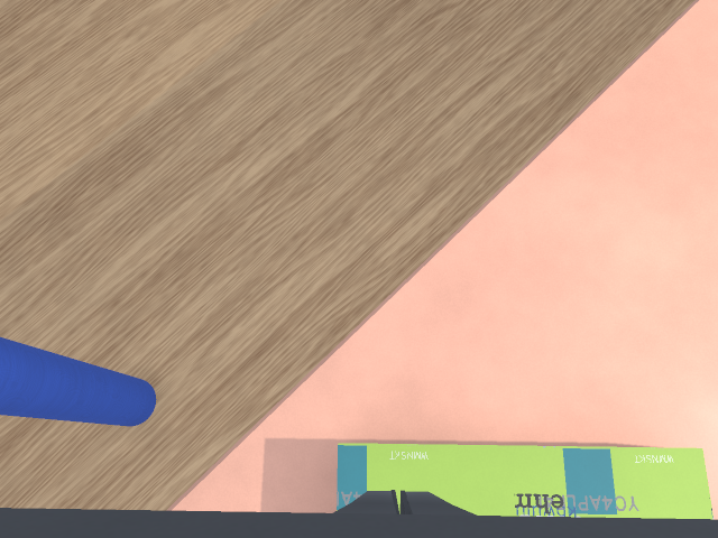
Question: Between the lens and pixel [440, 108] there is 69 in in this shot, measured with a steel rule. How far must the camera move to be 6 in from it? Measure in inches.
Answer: 63 in

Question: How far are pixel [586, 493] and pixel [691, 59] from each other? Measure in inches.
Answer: About 13.6 in

